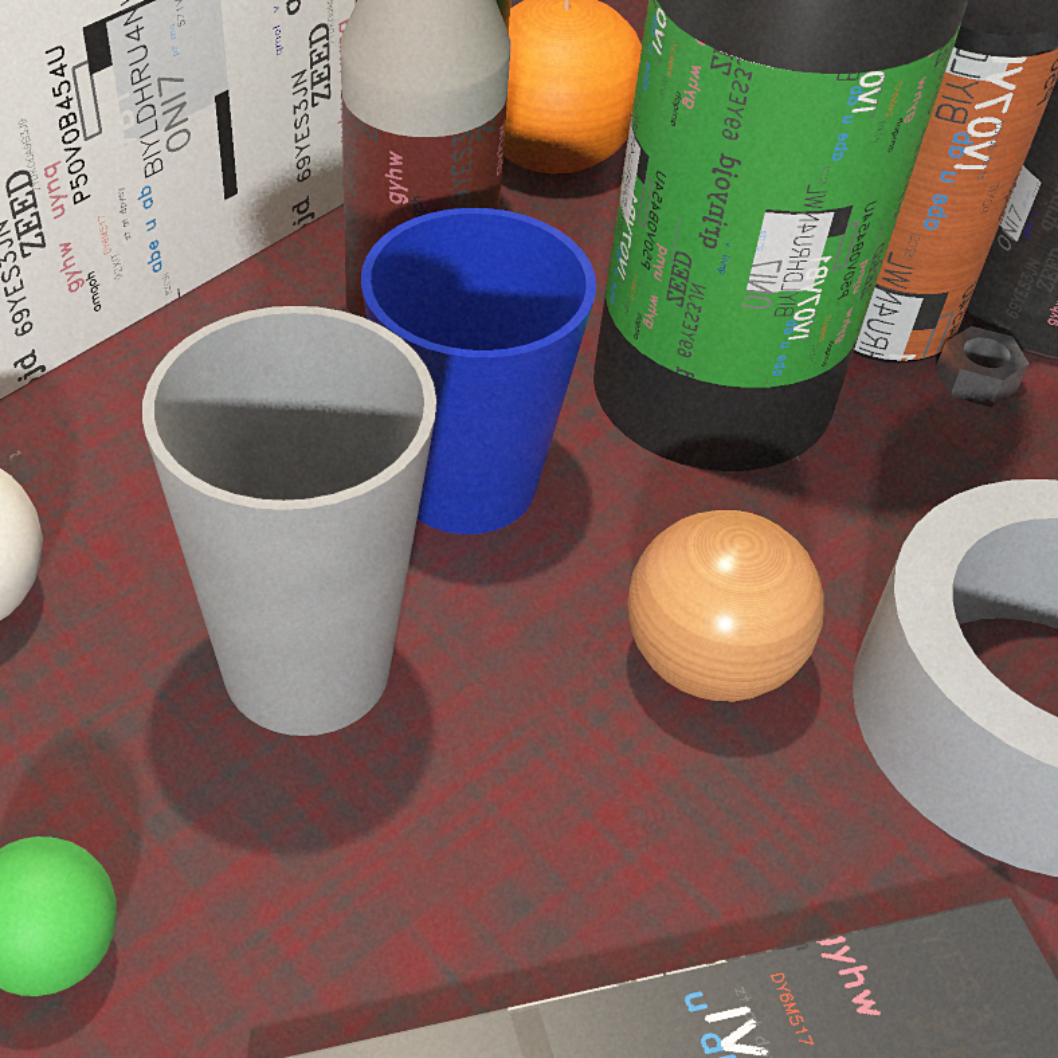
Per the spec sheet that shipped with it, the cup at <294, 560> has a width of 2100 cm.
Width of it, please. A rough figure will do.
That 2100 cm doesn't fit this picture. I'd estimate 7 cm.
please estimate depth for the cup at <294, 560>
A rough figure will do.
36 cm
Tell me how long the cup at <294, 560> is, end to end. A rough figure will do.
12 cm
